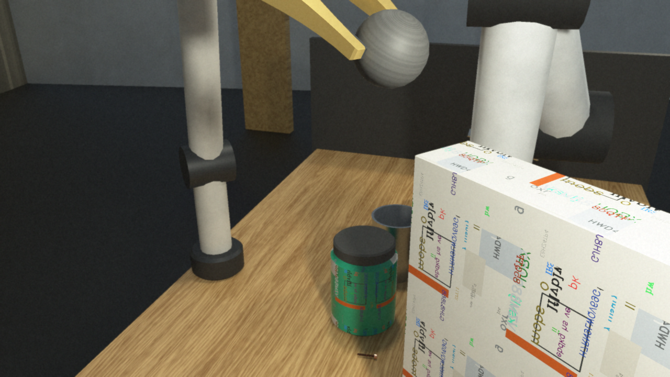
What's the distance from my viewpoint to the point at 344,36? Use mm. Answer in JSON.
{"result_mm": 269}
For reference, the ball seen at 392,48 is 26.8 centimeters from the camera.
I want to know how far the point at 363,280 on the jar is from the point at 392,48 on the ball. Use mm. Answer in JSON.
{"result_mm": 392}
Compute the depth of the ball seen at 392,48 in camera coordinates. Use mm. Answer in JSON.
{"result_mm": 268}
